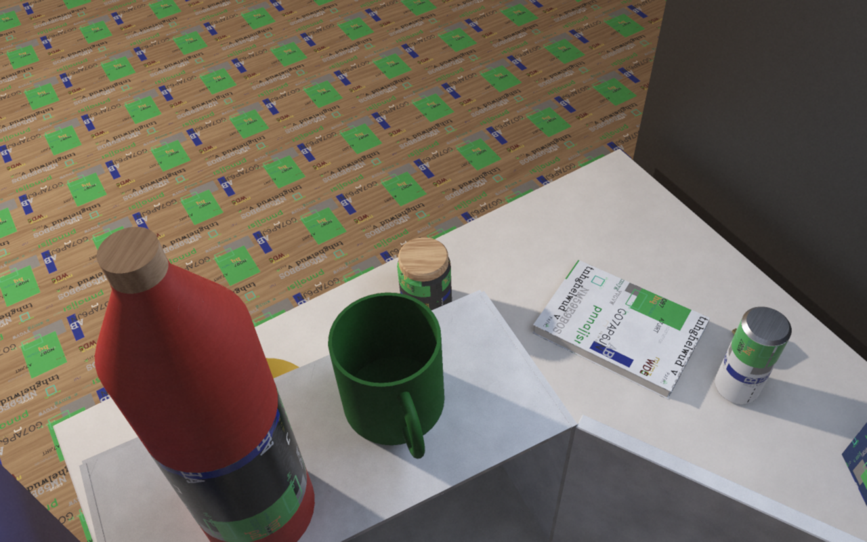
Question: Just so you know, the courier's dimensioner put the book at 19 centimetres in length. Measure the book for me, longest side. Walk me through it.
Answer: Real size ≈ 19.0 cm (given)
Answer: 19.0 cm
